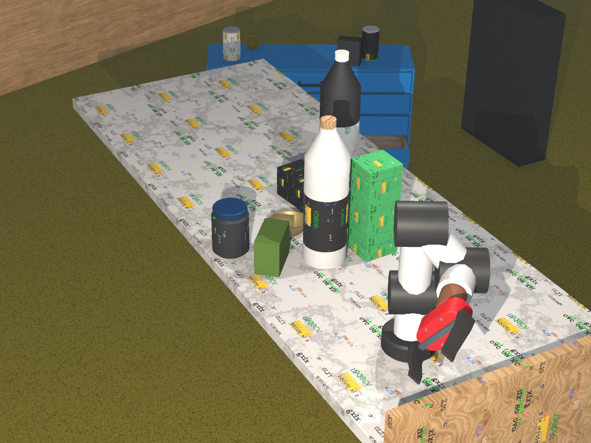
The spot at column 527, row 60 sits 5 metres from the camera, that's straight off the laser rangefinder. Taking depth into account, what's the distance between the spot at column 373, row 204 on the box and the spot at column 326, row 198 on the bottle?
0.12 metres

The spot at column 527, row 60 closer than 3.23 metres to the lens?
No

